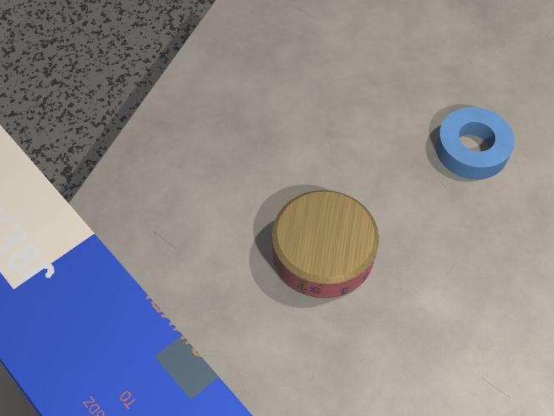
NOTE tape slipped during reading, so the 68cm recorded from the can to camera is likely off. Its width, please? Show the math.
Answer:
Depth: about 58.0 cm
Edges: (272, 244), (378, 244)
Size in pixels = 378 - 272 = 106 px
Focal length: about 740 px
Physical size = depth * size in pixels / focal length = 58.0 * 106 / 740 = 8.3 cm
